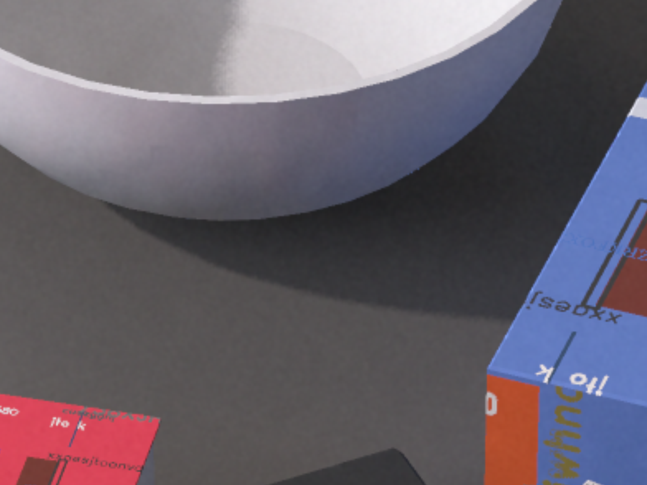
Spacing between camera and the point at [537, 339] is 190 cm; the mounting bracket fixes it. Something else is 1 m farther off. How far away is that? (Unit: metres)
That would be 2.9 m.
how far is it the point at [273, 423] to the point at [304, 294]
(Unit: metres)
Straight line: 0.06 m.
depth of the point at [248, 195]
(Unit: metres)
2 m from the camera.
